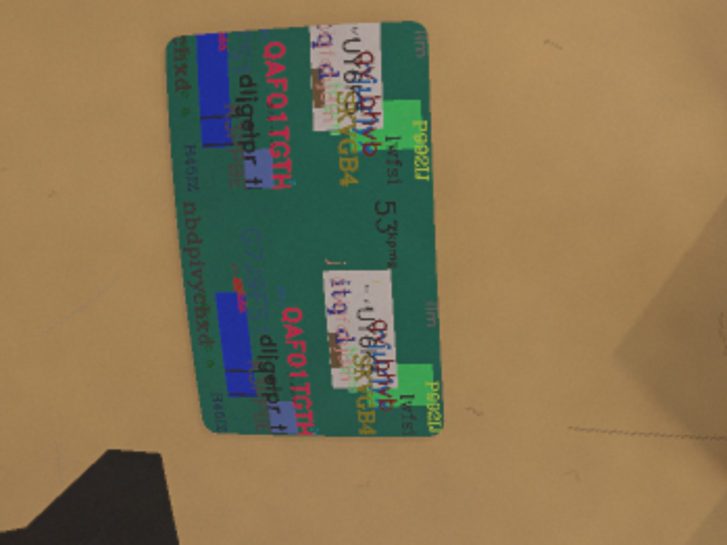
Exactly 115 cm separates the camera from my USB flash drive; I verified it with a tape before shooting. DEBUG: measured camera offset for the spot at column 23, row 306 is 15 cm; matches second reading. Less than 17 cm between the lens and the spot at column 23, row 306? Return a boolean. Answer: True
